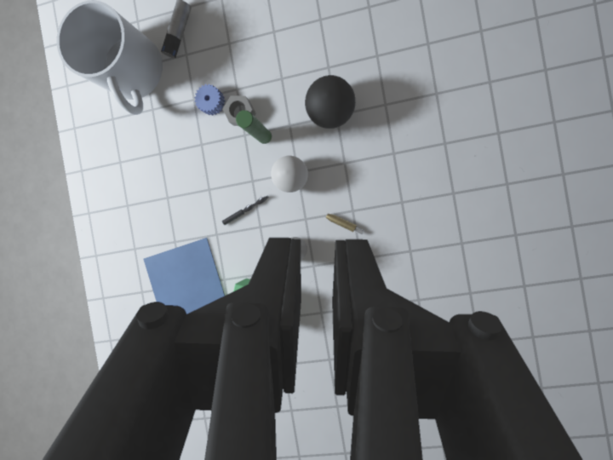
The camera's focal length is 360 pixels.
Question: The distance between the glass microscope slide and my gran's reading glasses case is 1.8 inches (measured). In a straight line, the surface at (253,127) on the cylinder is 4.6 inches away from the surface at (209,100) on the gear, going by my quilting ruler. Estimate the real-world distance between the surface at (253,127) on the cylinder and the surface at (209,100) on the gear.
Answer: 4.6 inches

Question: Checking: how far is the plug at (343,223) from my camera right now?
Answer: approximately 19.3 inches

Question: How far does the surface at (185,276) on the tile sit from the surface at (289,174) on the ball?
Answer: approximately 8.9 inches

